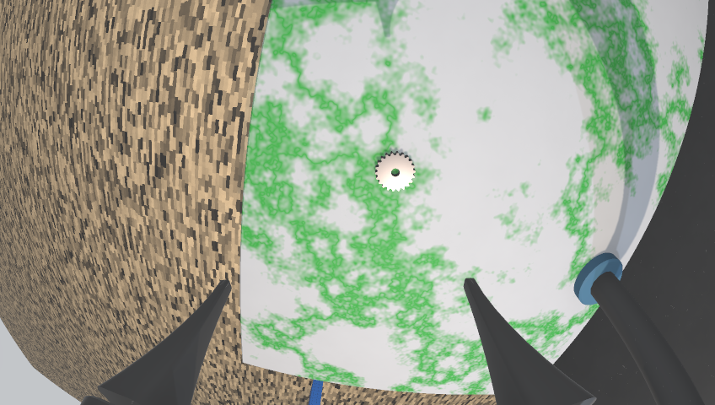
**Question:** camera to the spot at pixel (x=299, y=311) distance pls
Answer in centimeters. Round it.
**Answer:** 41

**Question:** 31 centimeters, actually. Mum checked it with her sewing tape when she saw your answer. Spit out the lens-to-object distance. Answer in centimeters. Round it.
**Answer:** 31

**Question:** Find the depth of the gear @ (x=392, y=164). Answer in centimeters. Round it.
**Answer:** 23

